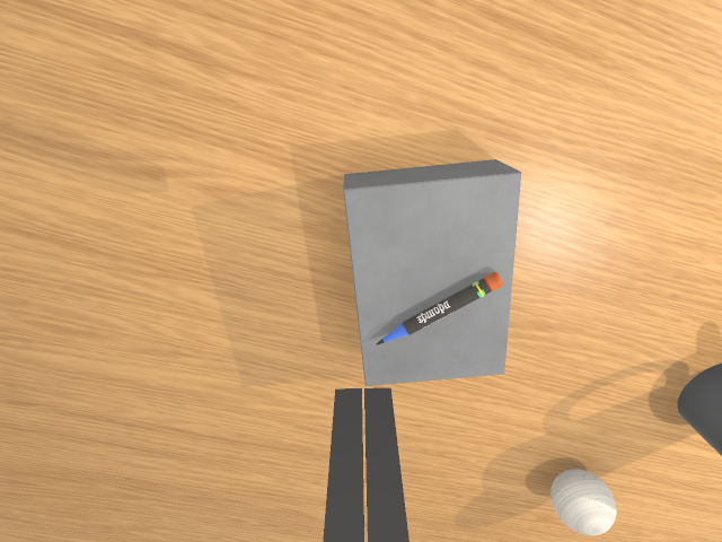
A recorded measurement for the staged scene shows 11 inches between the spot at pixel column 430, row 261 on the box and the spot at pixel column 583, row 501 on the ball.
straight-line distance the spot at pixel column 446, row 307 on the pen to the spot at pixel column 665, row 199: 6.9 inches.
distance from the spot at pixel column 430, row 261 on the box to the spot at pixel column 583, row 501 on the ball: 11 inches.
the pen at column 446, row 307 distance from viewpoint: 9.4 inches.
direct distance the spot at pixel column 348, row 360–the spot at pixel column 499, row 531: 11.2 inches.
